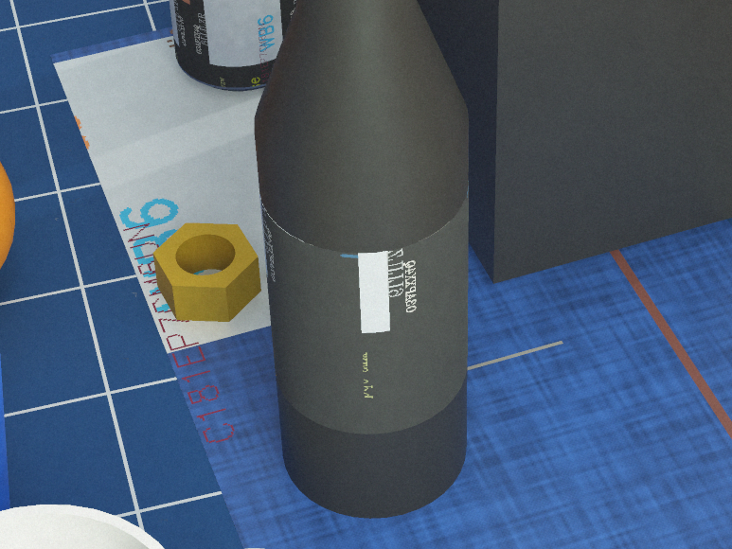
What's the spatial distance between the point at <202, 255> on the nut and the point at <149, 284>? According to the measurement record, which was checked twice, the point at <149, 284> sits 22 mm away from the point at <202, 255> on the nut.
22 mm
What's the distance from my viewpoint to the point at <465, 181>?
575 mm
